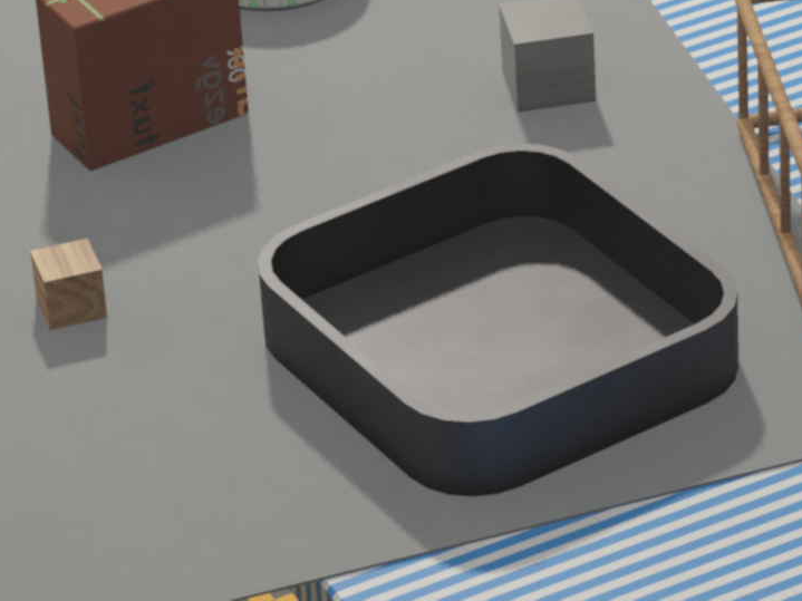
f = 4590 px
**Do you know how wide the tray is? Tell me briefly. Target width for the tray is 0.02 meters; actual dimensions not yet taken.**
Somewhere near 0.17 meters.

